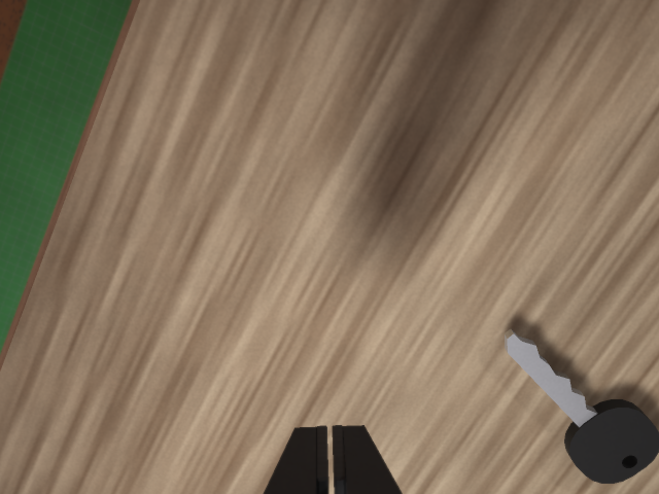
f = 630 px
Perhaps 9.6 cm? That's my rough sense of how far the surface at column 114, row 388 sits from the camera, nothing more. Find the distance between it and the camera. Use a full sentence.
The scene depth at the surface at column 114, row 388 is 16 cm.
